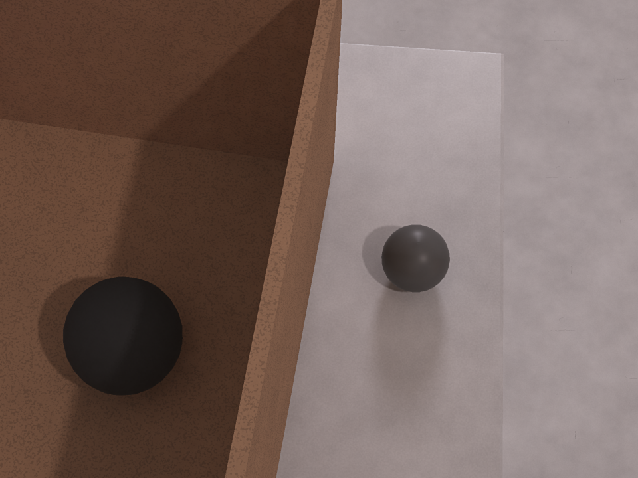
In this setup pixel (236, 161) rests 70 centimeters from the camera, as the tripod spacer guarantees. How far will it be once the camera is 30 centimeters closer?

40 centimeters

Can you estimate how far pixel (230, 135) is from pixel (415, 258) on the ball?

12.3 centimeters

